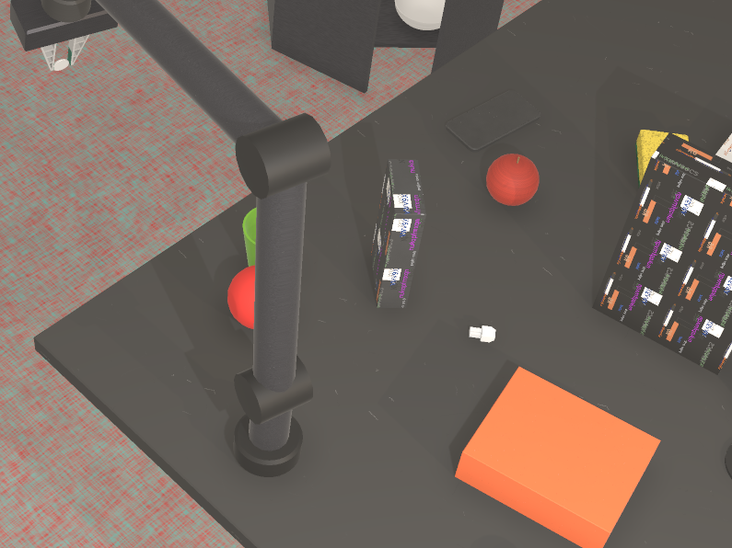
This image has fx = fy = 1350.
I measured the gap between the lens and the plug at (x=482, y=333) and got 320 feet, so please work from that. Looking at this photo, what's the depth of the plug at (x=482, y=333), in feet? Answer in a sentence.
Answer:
It looks closer to 5.7 feet, so I'd double-check that 320 feet.
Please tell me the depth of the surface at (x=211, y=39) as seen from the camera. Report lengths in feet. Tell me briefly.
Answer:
Approximately 11.3 feet.
